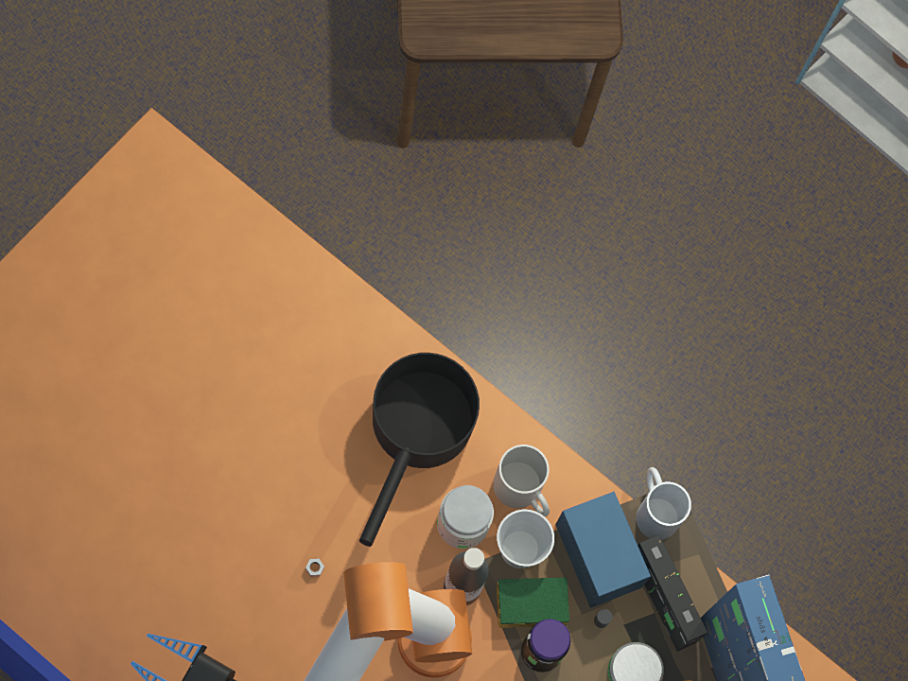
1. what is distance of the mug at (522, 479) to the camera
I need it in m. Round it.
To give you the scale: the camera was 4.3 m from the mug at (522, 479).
4.3 m.
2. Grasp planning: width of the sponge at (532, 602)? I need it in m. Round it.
Around 0.1 m.
